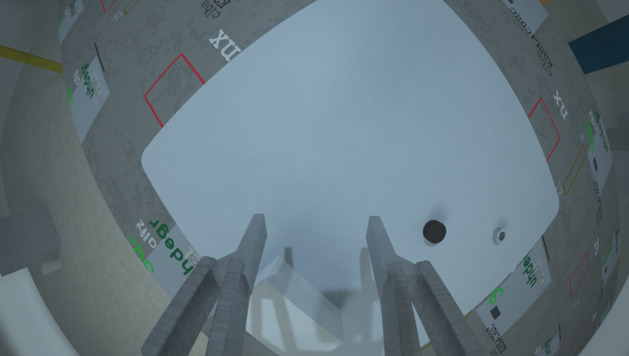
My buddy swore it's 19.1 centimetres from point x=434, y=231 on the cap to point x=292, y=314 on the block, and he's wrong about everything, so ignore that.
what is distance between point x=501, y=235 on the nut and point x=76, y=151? Approx. 219.6 centimetres.
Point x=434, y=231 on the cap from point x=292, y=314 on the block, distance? Approx. 14.8 centimetres.
